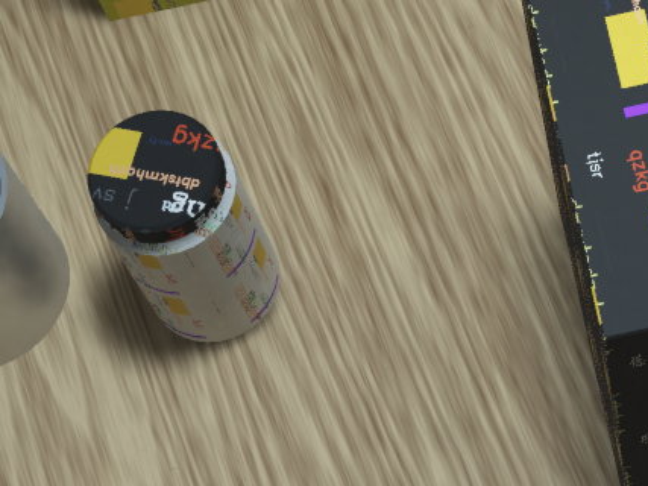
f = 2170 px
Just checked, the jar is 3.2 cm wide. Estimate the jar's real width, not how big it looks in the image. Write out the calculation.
True size ≈ 3.2 cm (as stated)
There's nothing to calculate: the width is 3.2 cm.
